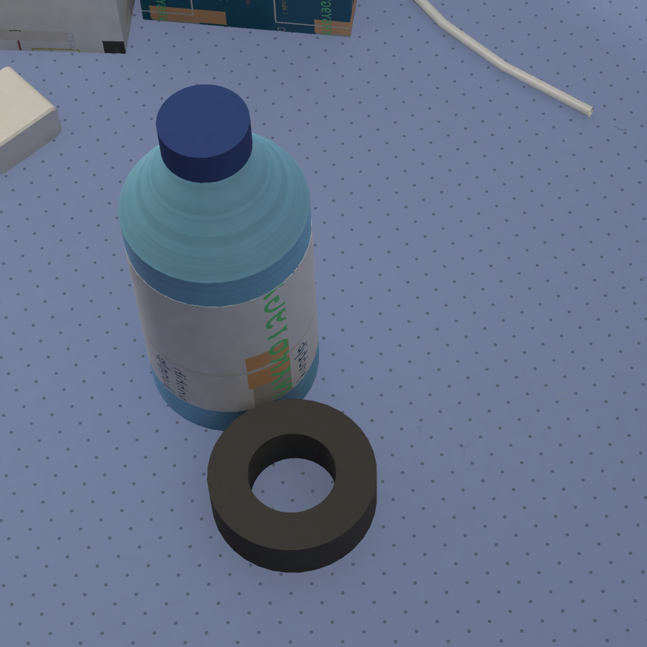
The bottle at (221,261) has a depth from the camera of 568 millimetres.
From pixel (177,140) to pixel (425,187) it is 190 millimetres.
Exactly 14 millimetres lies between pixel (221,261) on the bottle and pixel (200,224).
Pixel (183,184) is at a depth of 549 millimetres.
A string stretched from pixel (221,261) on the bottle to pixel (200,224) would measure 14 millimetres.
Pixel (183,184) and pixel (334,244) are 148 millimetres apart.
